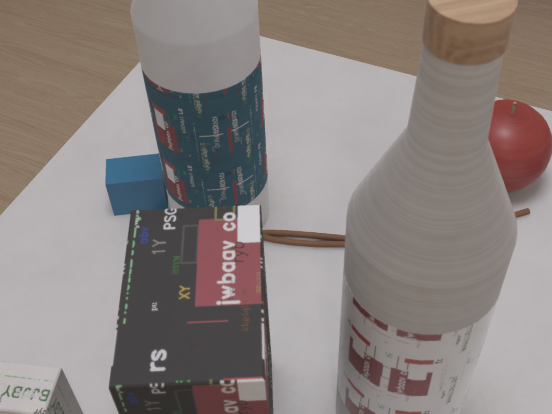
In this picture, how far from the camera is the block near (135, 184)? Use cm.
Estimated at 57.6 cm.
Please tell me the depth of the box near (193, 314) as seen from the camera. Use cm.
It's roughly 34.8 cm from the lens.
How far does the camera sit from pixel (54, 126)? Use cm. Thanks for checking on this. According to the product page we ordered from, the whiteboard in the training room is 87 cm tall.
Somewhere near 161 cm.
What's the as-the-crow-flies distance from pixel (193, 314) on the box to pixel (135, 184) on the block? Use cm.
Somewhere around 24.6 cm.
